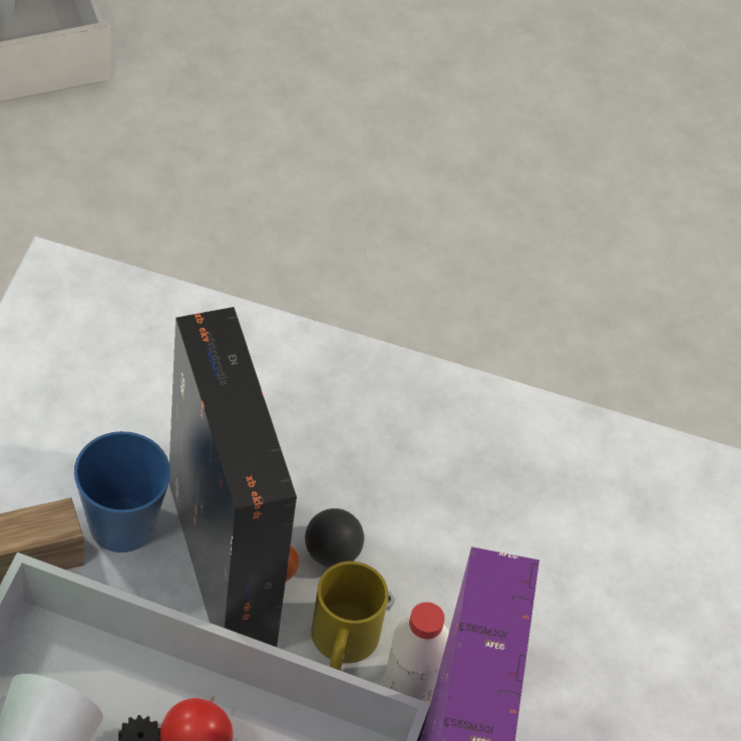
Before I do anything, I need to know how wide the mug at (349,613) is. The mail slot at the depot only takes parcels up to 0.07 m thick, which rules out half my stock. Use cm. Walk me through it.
Depth ≈ 201.7 cm
Opposite edges: (313, 610), (382, 621)
Apparent size = √((382 - 313)² + (621 - 610)²) = 70 px
Focal length ≈ 2210 px
Real size = depth · apparent size / focal length = 201.7 · 70 / 2210 = 6.4 cm
